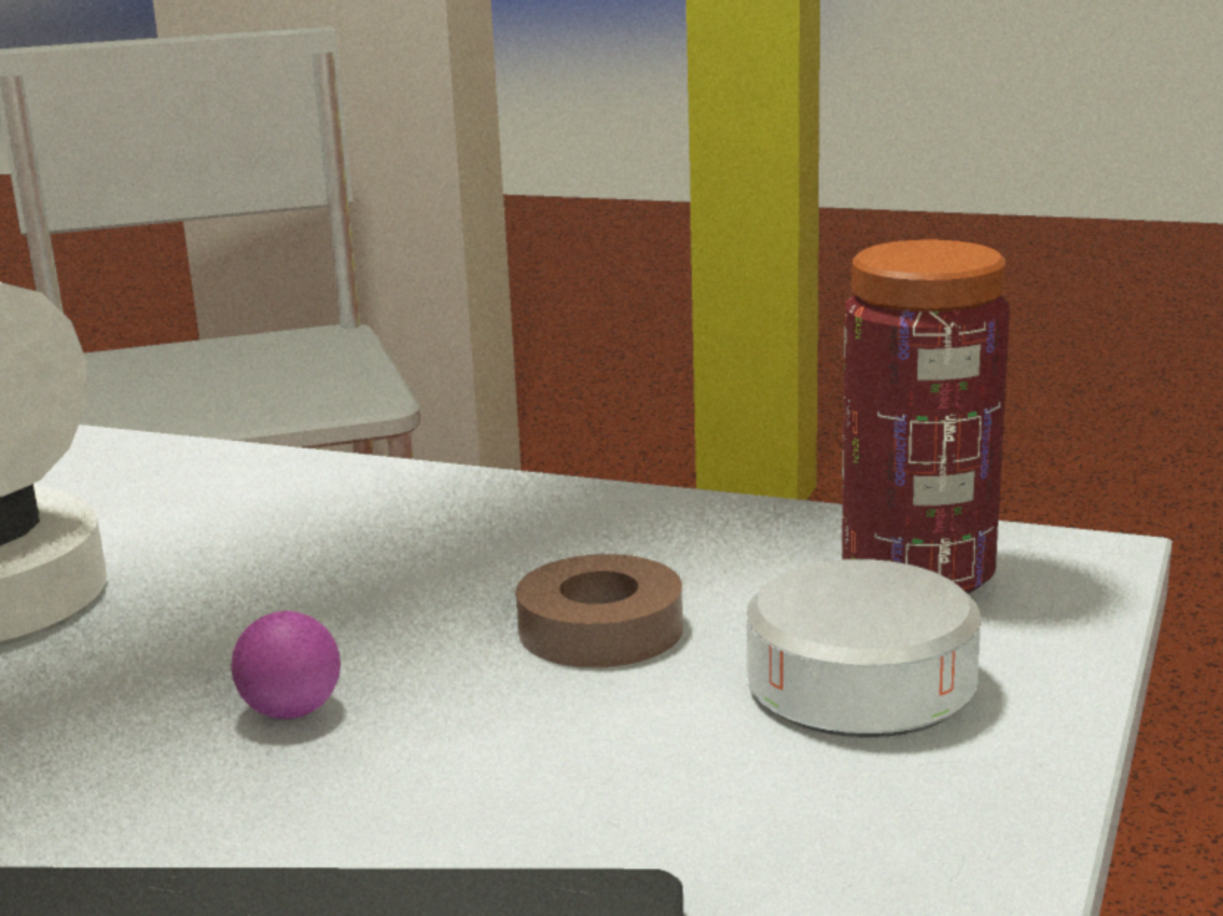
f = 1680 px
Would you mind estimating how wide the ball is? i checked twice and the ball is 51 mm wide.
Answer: 51 mm
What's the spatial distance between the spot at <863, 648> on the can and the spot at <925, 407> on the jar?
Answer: 160 mm
